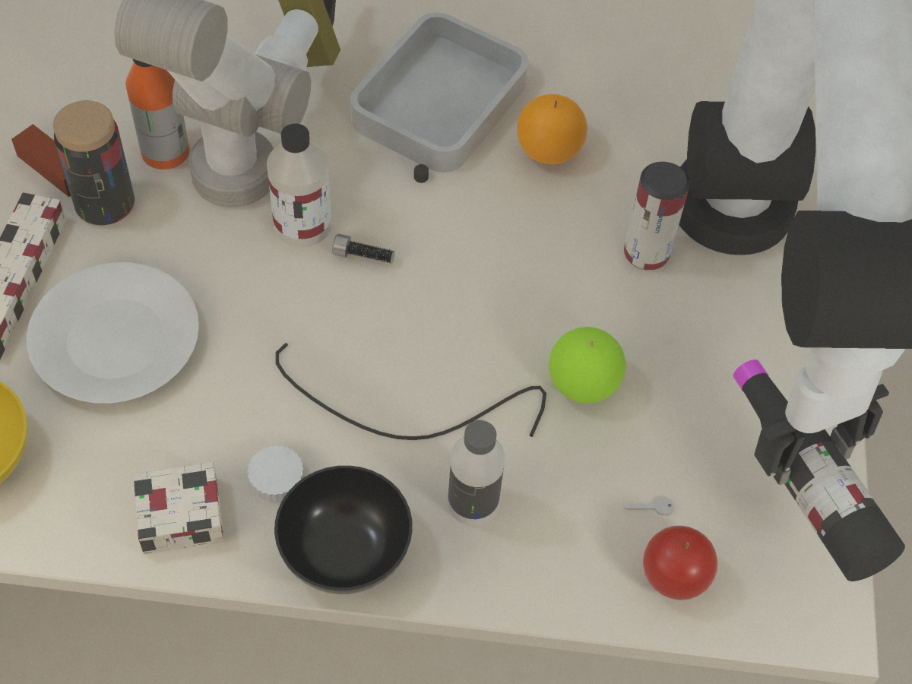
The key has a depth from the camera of 1.4 m.
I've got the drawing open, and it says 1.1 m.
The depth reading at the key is 1.1 m.
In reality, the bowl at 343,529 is 0.1 m wide.
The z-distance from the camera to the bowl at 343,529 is 1.1 m.
